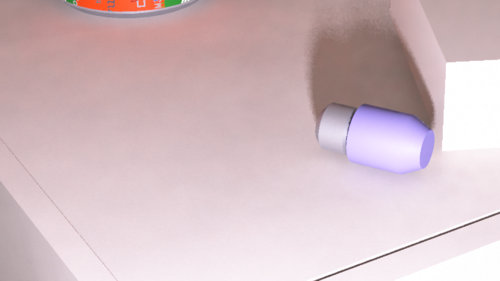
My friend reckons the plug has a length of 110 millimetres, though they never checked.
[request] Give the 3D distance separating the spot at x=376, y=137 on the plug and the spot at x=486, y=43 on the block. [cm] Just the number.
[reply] 5.4
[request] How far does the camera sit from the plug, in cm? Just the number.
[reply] 45.2
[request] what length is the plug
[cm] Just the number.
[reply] 4.1
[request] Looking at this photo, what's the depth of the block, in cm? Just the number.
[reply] 47.2
